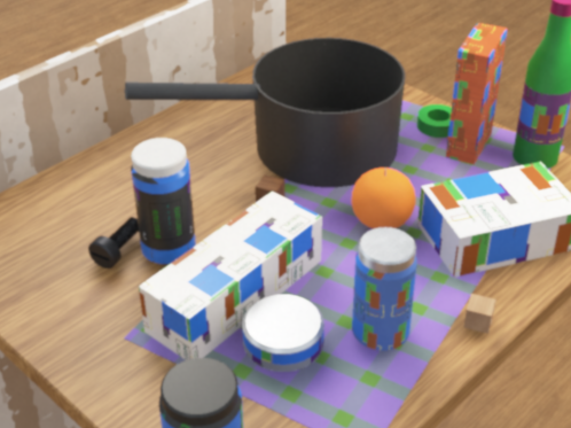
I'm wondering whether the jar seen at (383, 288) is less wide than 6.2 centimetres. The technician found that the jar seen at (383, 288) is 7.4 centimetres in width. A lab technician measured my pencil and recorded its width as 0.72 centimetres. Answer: No
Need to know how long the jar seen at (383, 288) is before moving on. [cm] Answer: 16.8
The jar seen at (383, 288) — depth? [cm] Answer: 115.4
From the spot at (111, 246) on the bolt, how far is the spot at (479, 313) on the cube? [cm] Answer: 53.6
